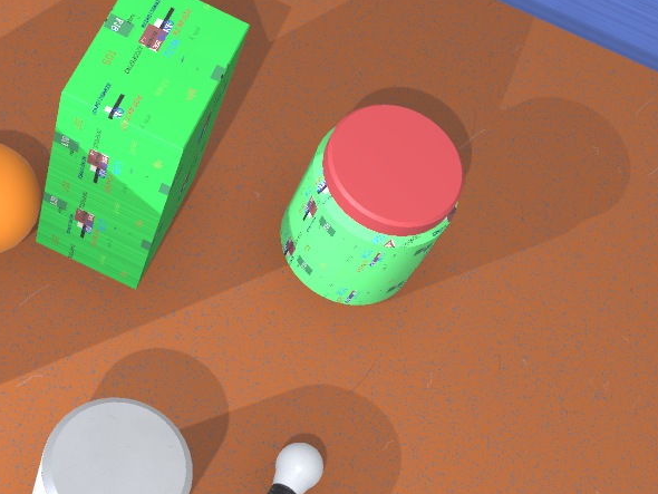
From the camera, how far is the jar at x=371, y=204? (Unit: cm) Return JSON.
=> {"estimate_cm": 75.2}
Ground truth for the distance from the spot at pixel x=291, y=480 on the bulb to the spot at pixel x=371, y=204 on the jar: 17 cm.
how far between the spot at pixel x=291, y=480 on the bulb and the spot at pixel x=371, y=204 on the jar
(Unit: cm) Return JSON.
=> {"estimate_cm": 17}
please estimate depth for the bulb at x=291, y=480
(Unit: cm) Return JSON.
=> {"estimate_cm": 78.1}
